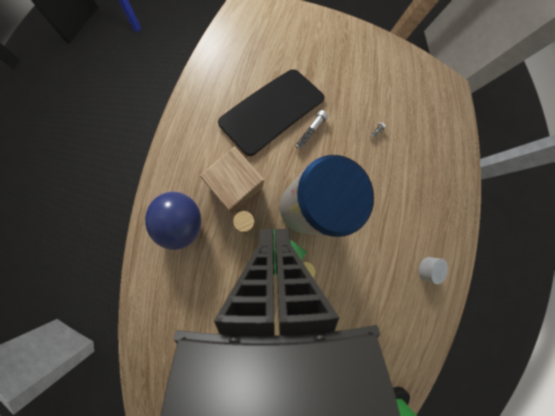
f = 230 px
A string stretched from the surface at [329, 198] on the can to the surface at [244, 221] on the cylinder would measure 10.2 centimetres.
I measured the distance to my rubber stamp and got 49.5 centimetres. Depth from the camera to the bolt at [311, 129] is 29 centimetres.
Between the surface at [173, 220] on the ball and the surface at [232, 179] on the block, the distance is 7.6 centimetres.
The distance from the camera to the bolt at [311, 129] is 29 centimetres.
